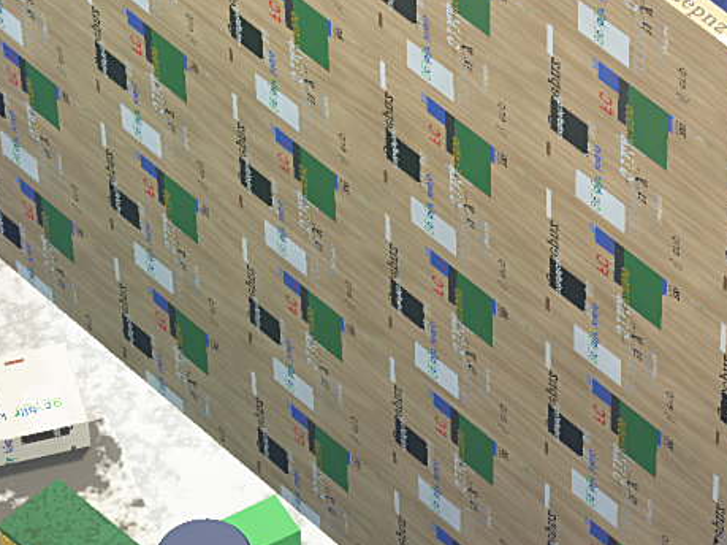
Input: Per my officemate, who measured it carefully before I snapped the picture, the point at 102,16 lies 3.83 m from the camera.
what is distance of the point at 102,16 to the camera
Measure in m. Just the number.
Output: 3.83
